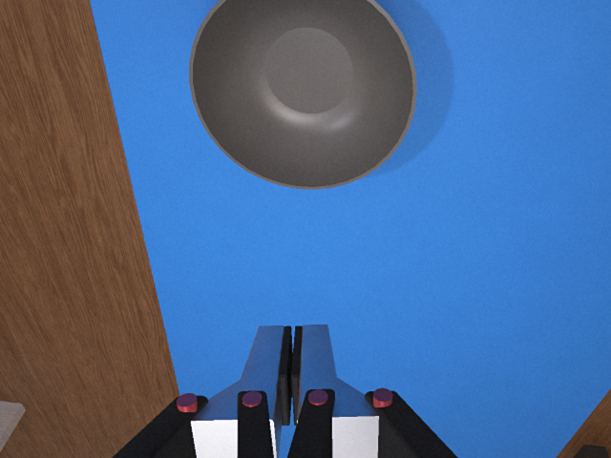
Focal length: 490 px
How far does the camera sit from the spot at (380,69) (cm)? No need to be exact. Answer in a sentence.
The range from the camera to the spot at (380,69) is 40 cm.

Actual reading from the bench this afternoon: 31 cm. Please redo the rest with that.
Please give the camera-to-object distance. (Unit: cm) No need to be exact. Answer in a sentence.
Measured from the camera, the spot at (380,69) is 31 cm away.

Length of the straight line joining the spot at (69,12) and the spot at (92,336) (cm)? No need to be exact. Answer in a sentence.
The direct distance between the spot at (69,12) and the spot at (92,336) works out to 99 cm.

